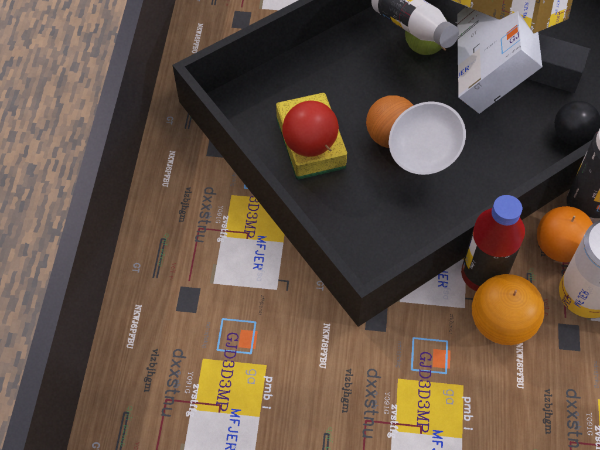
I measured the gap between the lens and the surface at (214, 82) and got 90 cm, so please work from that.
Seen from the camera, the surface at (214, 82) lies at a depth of 90 cm.
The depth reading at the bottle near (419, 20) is 85.5 cm.
